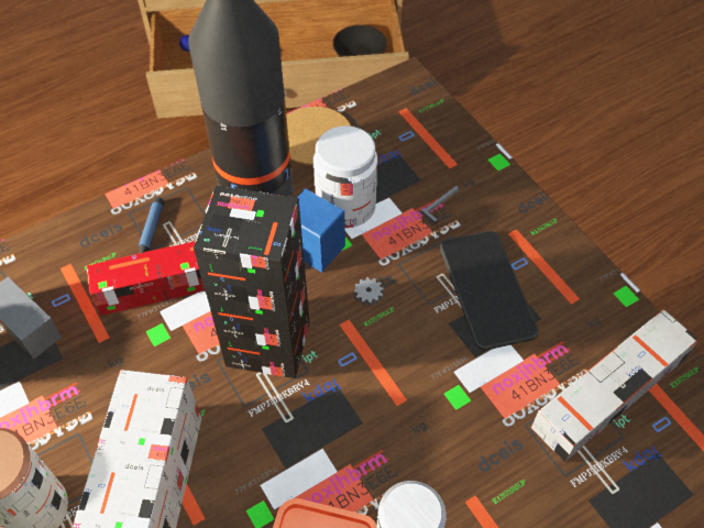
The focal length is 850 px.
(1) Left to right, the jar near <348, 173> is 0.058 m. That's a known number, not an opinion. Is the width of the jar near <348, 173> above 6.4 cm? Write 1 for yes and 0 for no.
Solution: 0
